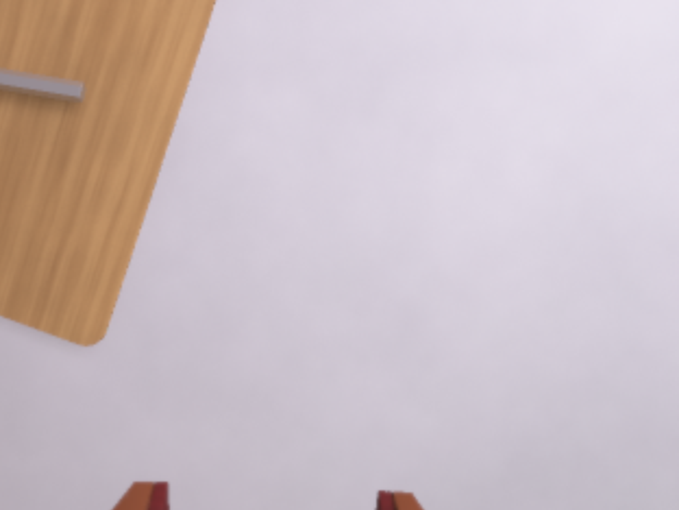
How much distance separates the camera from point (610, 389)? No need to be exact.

0.34 m

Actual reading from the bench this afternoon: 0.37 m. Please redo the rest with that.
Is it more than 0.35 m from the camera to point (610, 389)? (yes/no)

yes

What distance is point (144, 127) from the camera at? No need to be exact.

0.35 m

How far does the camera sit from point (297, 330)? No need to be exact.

0.36 m

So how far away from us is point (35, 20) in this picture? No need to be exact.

0.34 m

